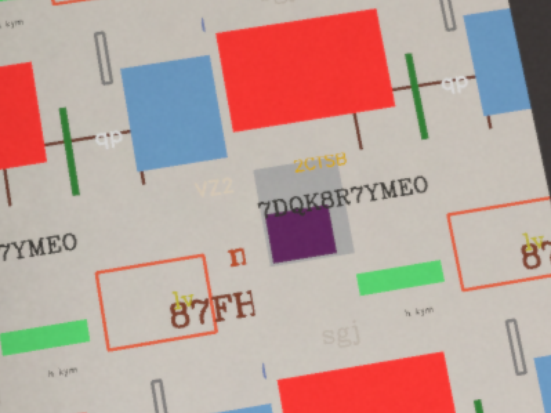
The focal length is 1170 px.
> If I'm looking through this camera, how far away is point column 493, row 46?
9.1 in
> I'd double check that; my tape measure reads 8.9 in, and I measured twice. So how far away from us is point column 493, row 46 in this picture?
8.9 in
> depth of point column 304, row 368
8.4 in
